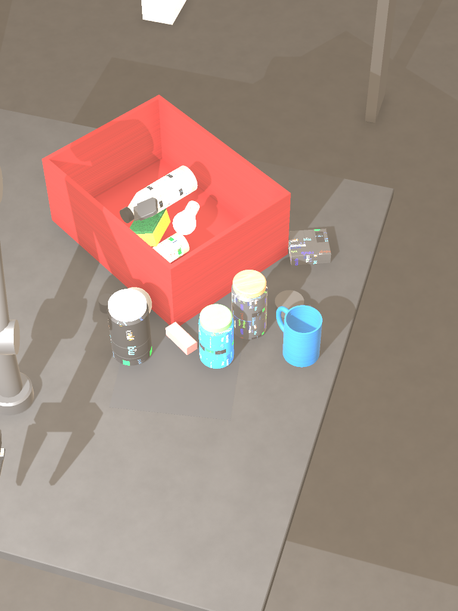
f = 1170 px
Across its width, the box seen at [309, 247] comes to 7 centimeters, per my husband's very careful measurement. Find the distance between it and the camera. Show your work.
Actual size = 7.0 cm, as given
Endpoints: (288, 248), (329, 245)
Apparent size = sqrt((329 - 288)^2 + (248 - 245)^2) = 41 px
Distance = focal length * actual size / apparent size = 1170 * 7.0 / 41 = 199.8 cm
